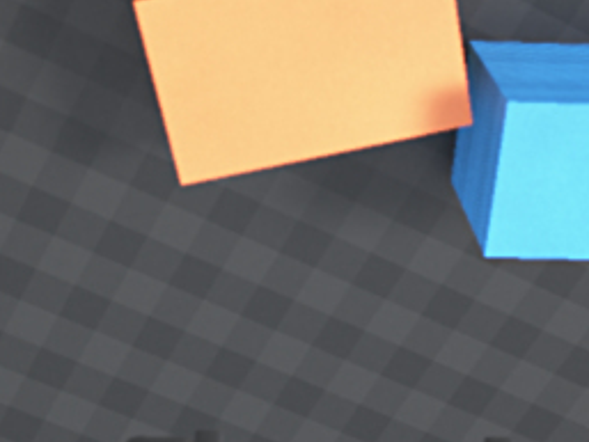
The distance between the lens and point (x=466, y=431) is 0.286 metres.
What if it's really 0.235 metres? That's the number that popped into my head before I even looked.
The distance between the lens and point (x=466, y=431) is 0.286 metres.
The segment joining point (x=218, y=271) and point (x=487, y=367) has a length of 0.066 metres.
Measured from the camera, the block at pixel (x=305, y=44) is 0.215 metres away.
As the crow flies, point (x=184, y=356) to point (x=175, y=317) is 0.01 metres.
